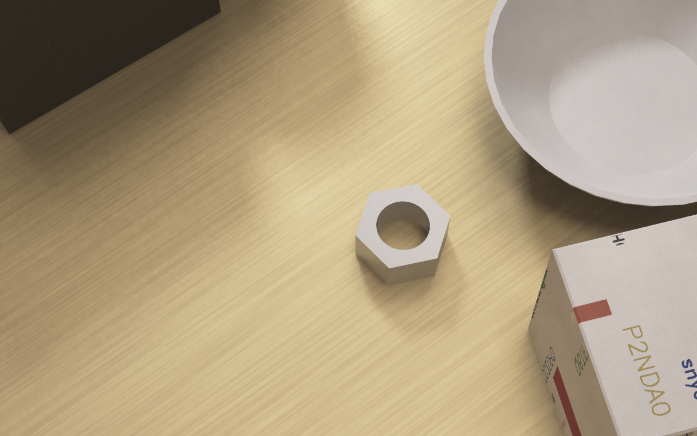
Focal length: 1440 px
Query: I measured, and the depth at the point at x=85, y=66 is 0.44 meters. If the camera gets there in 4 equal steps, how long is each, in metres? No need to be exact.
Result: 0.11 meters
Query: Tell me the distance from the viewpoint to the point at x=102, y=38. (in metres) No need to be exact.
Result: 0.43 meters
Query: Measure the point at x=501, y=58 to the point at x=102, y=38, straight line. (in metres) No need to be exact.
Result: 0.12 meters
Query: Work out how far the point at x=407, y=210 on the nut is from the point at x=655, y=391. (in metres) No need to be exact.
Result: 0.1 meters
